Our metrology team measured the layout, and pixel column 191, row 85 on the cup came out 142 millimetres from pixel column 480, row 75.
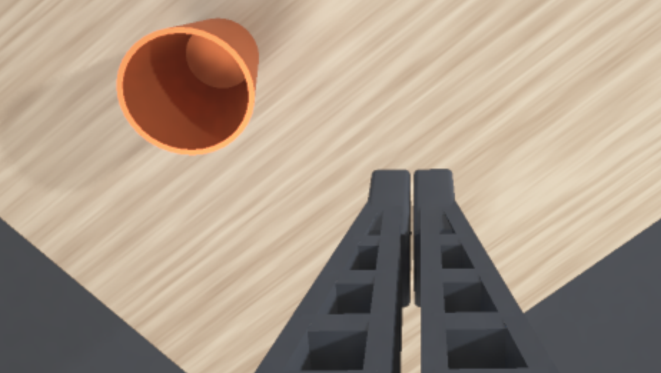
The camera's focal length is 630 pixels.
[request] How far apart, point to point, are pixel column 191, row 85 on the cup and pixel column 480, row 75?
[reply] 142 millimetres
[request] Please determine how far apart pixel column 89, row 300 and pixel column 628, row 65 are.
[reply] ~844 millimetres
